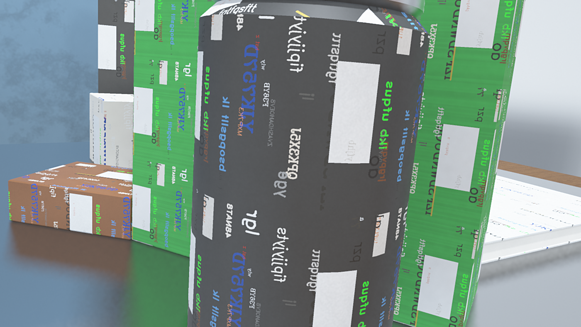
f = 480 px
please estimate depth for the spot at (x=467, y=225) 20 centimetres
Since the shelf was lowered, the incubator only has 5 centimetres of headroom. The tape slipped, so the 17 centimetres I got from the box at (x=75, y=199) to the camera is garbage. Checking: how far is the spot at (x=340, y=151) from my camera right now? 13 centimetres
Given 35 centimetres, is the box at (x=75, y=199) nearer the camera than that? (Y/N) Y
